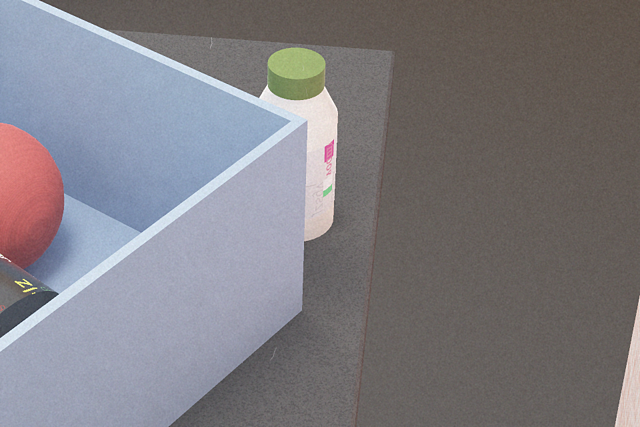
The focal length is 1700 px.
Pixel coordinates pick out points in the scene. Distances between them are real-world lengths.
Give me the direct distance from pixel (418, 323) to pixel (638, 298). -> 26.4 centimeters
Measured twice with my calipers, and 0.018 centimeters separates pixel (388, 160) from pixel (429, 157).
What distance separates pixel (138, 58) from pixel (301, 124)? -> 10.1 centimeters
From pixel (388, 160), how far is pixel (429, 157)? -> That 0.018 centimeters doesn't fit this picture. I'd estimate 5.4 centimeters.
